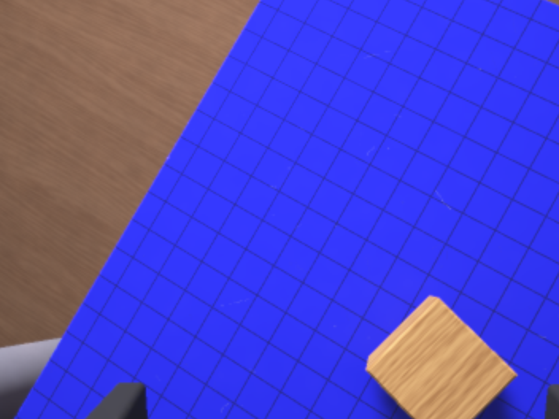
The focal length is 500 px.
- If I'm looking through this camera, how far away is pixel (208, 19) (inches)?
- Depth: 55.7 inches.
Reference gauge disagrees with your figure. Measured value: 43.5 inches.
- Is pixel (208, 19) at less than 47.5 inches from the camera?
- Yes
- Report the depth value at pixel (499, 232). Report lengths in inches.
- It's 9.4 inches away.
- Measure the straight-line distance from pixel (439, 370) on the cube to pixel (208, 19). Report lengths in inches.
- I get 41.2 inches.
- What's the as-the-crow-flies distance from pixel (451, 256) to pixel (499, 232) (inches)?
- Straight line: 1 inch.
